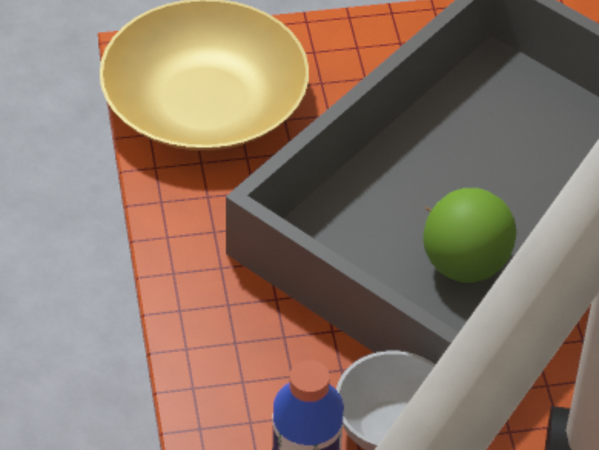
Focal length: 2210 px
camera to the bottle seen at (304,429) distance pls The depth of the bottle seen at (304,429) is 1.68 meters.
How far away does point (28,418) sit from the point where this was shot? The range from the camera to point (28,418) is 2.71 meters.
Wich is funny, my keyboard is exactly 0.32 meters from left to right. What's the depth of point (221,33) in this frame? Point (221,33) has a depth from the camera of 2.07 meters.
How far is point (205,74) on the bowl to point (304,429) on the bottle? In the real scene, point (205,74) on the bowl and point (304,429) on the bottle are separated by 0.48 meters, point to point.
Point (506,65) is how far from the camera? In camera coordinates, point (506,65) has a depth of 2.07 meters.
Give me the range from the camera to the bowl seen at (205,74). Seen from the camera, the bowl seen at (205,74) lies at a depth of 2.05 meters.
